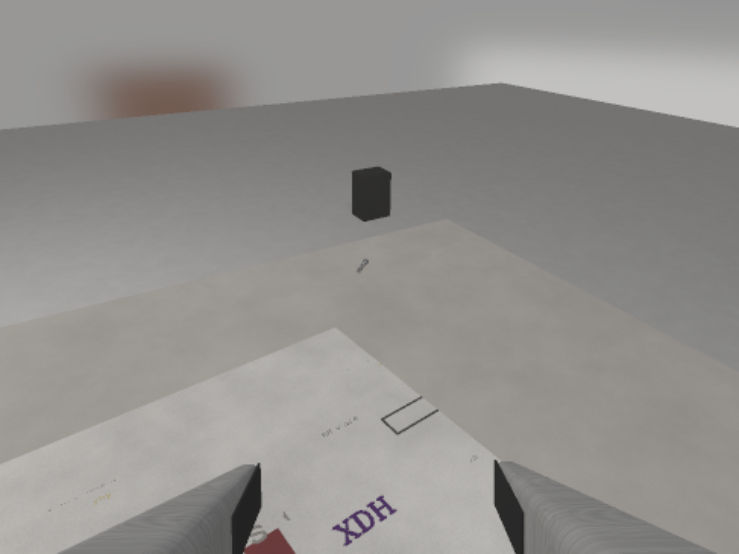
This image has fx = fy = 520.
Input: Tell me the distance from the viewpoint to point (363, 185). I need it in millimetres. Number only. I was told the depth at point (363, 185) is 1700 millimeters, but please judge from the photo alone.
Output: 2185
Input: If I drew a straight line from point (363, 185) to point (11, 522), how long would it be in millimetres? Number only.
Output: 2037
